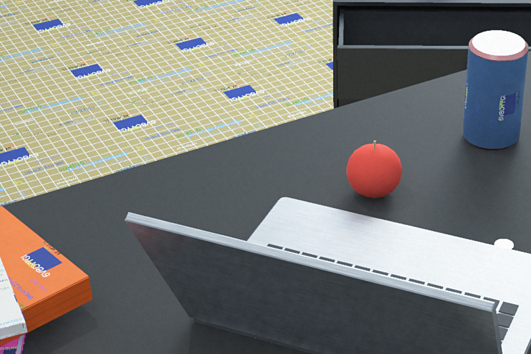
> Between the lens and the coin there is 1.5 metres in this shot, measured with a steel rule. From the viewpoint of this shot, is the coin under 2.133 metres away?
yes
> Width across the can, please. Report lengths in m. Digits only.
0.075
